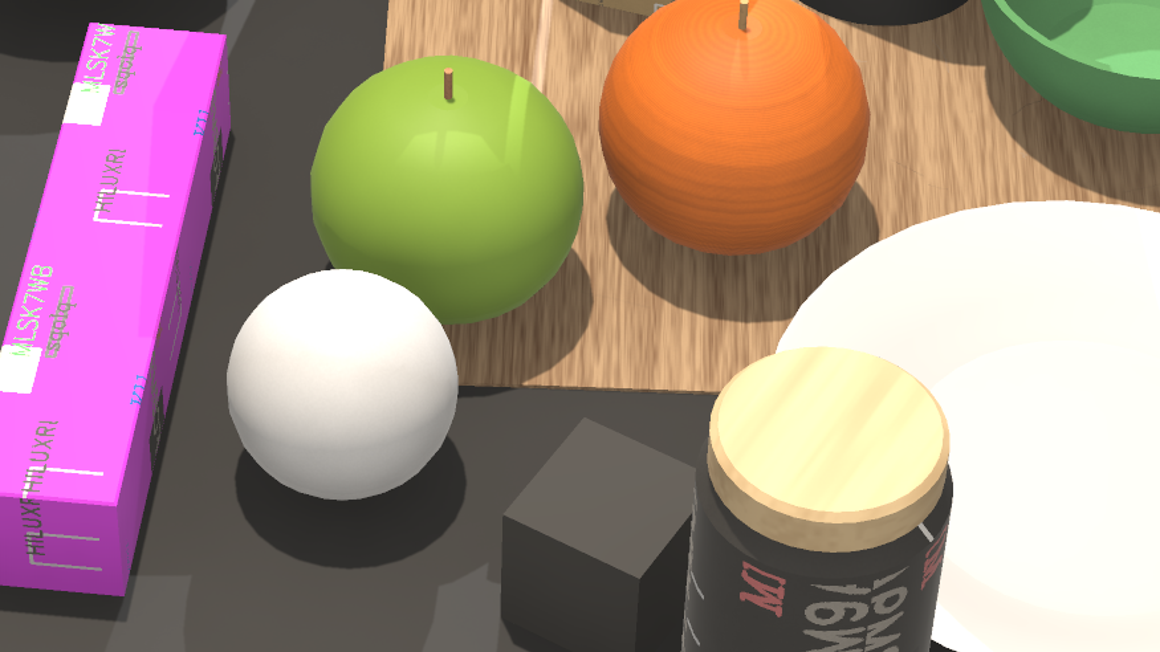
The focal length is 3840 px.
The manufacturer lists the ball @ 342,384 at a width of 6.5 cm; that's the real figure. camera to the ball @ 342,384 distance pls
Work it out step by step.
Actual size = 6.5 cm, as given
Endpoints: (227, 384), (456, 384)
Size in pixels = 456 − 227 = 229 px
Distance from the camera = focal length × actual size / size in pixels = 3840 × 6.5 / 229 = 109.0 cm
